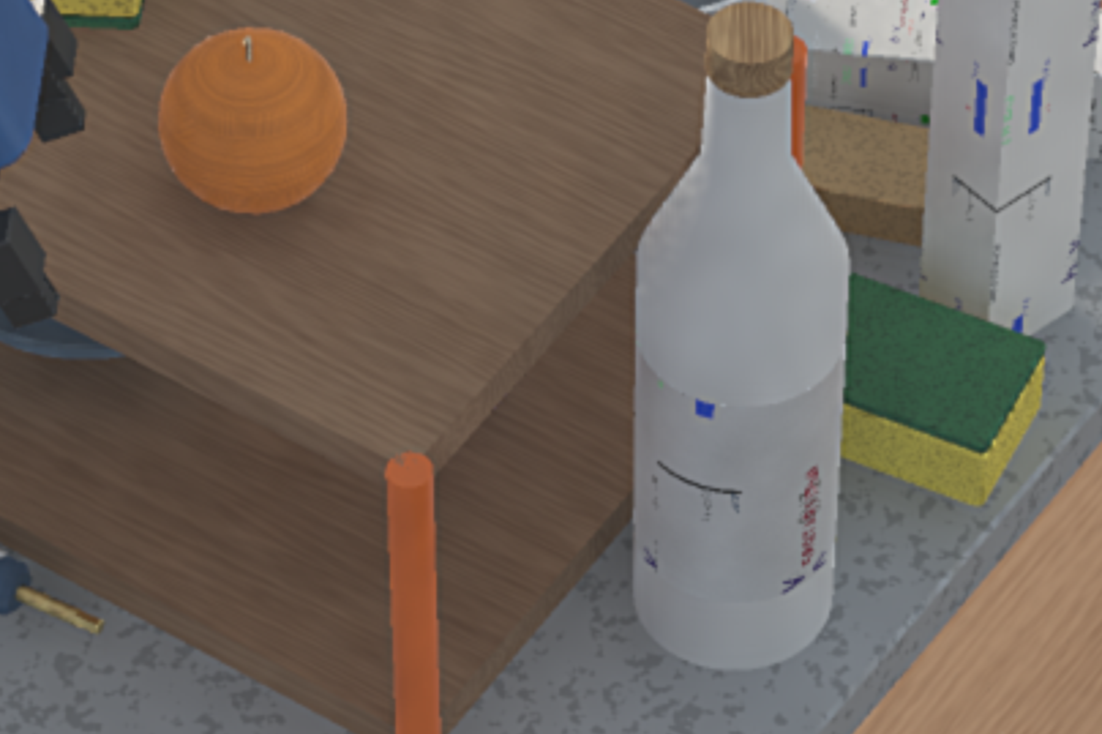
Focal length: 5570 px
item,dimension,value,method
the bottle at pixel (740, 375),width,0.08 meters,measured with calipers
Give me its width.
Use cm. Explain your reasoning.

Actual span ≈ 8.0 cm (as stated)
No estimate is needed, so the answer is 8.0 cm.
